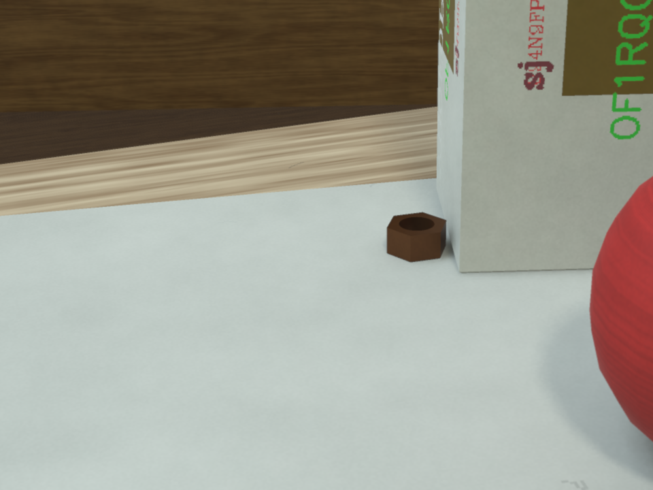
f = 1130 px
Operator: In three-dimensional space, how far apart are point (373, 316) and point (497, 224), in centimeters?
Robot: 4.6
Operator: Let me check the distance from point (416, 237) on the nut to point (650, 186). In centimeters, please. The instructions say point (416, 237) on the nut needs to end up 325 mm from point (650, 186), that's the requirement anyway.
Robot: 11.1
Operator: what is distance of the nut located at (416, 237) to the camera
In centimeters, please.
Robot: 32.3
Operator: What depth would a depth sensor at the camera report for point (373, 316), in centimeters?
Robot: 29.6
